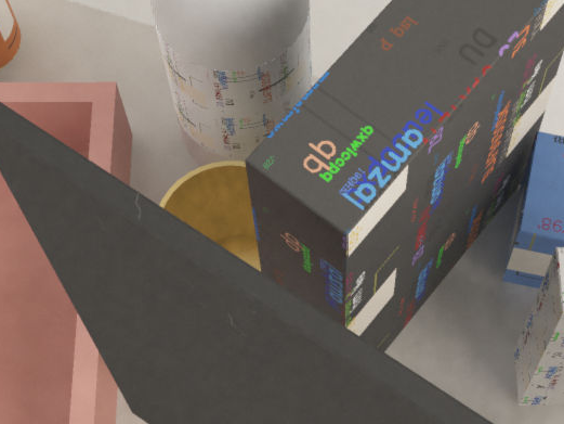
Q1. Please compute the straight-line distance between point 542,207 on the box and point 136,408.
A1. 10.6 inches.

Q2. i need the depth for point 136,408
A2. 27.1 inches.

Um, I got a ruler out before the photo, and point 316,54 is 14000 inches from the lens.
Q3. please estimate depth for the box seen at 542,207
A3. 31.6 inches.

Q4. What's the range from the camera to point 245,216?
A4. 34.4 inches.

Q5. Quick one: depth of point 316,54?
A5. It looks closer to 66.1 inches, so I'd double-check that 14000 inches.

